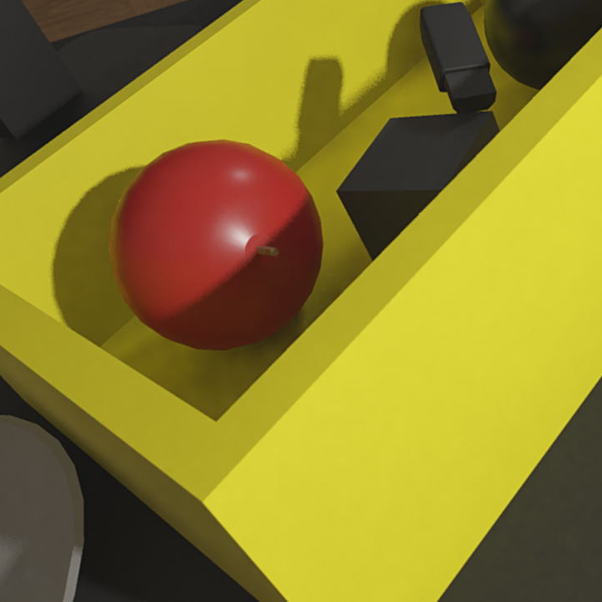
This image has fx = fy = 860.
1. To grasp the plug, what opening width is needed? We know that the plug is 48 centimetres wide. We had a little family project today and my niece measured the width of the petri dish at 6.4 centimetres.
48 centimetres can't be right. It looks like about 1.9 centimetres.
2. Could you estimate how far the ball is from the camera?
31.3 centimetres
